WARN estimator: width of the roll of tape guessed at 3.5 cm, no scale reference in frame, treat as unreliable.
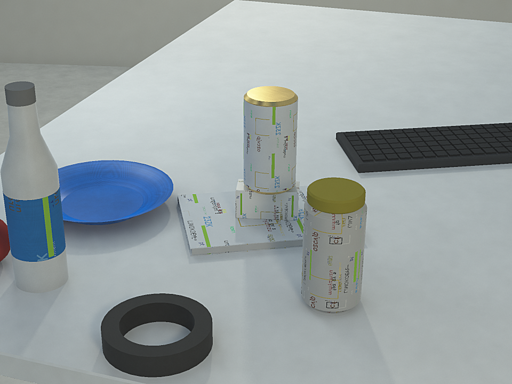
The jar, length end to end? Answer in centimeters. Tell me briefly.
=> 14.4 cm end to end.
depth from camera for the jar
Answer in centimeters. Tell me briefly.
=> About 88.7 cm from the camera.
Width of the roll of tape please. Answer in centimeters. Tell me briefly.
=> Roughly 10.9 cm.
